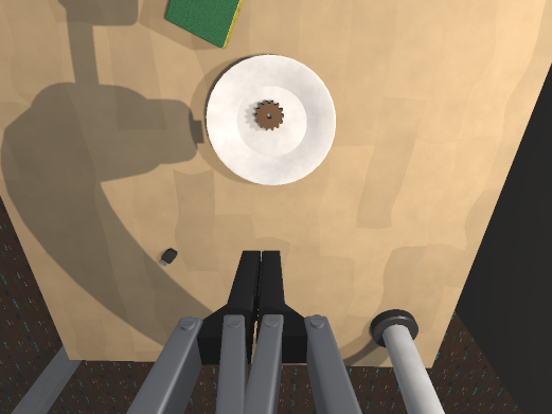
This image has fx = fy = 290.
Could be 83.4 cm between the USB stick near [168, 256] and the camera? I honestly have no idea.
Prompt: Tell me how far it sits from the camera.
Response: 51.3 cm

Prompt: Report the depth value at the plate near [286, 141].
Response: 41.8 cm

